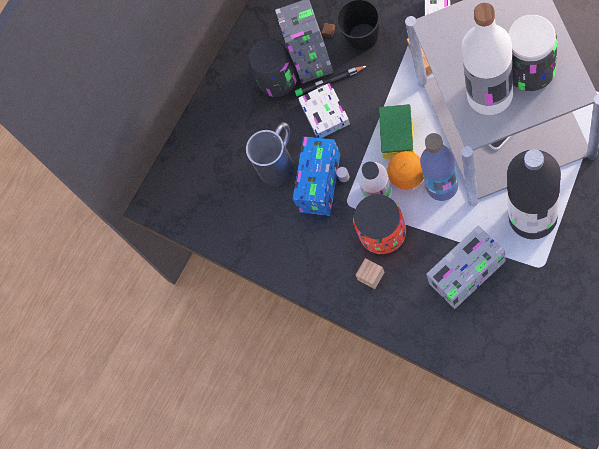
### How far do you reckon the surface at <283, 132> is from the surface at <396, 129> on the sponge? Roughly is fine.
about 0.2 metres

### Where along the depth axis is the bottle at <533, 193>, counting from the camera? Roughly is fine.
about 2.1 metres

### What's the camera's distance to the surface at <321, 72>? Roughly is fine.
about 2.4 metres

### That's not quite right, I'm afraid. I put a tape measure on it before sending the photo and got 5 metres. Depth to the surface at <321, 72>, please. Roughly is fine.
5 metres

